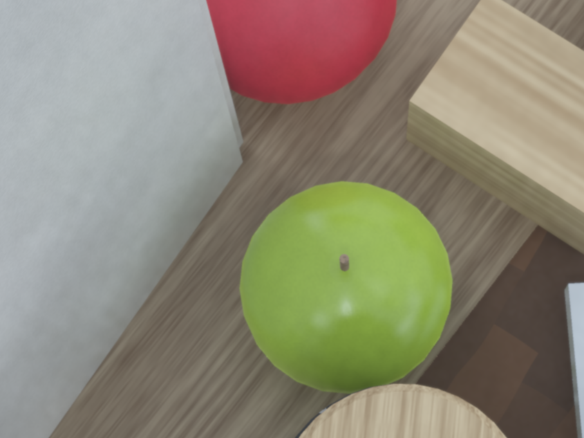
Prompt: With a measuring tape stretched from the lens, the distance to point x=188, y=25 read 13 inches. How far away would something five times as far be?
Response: 65 inches

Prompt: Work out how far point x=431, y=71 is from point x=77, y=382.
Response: 4.9 inches

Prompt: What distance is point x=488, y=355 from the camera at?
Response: 16.9 inches

